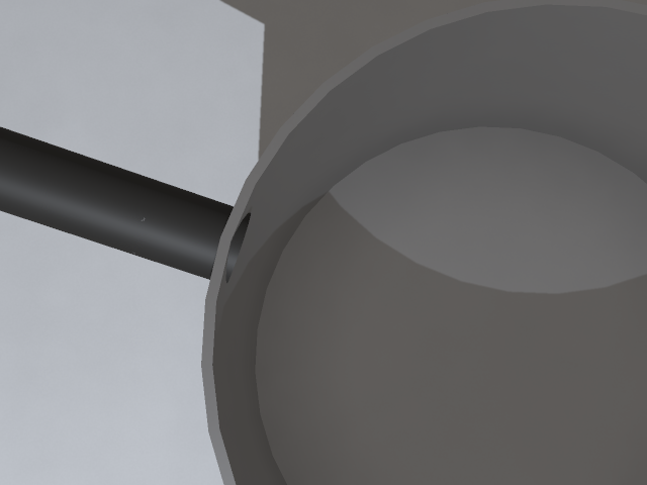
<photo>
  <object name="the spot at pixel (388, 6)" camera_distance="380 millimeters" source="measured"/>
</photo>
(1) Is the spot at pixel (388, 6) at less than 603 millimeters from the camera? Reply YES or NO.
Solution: YES
